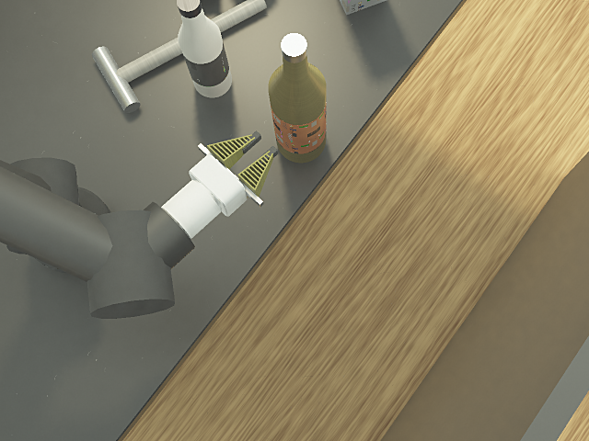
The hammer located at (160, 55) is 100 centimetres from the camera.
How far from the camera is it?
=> 100 centimetres
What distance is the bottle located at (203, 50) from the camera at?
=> 88.9 centimetres
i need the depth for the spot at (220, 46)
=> 90.6 centimetres
